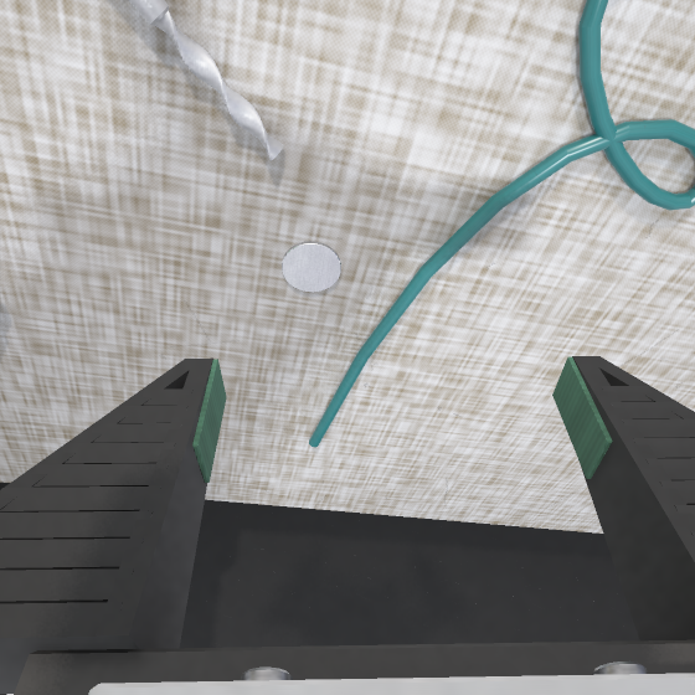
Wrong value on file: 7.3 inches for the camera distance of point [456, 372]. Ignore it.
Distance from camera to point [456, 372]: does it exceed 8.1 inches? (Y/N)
Y
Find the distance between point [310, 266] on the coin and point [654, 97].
5 inches
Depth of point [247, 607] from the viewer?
19.7 inches
